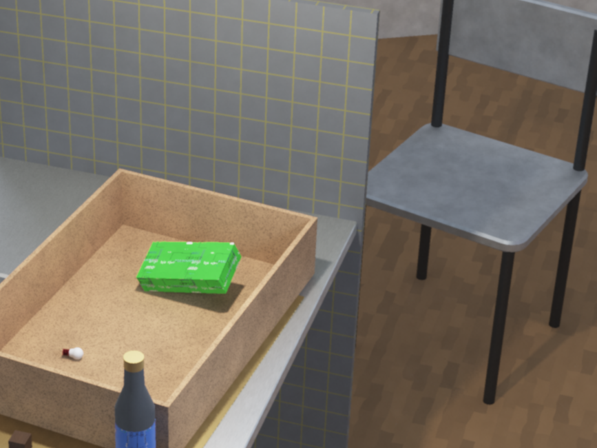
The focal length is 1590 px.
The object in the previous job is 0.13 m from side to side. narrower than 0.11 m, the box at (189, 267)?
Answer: Yes.
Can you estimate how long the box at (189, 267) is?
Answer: Around 0.18 m.
